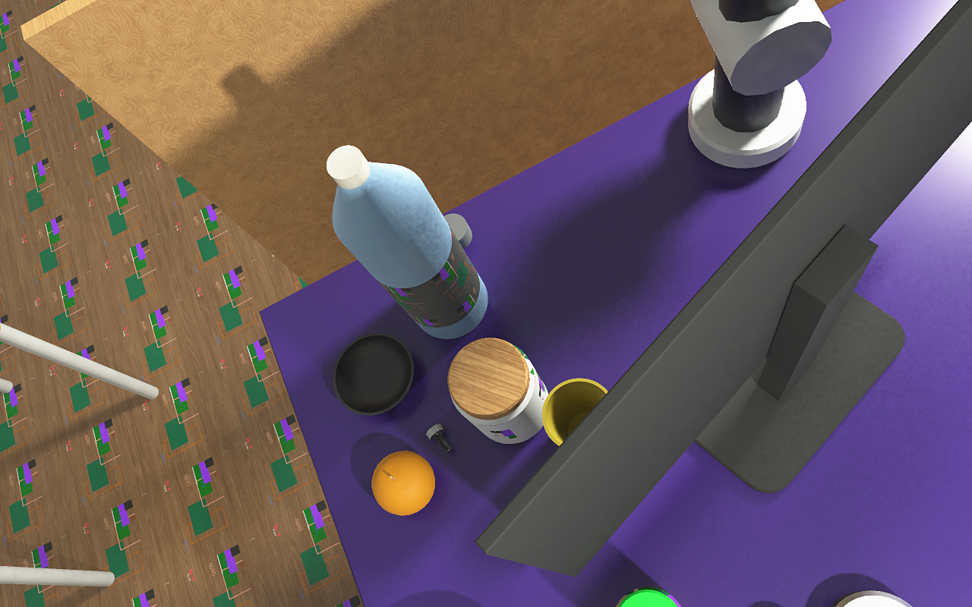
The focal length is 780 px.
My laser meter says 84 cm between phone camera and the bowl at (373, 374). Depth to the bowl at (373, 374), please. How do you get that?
Depth = 84.0 cm (given)
There's nothing to calculate: the depth is 84.0 cm.
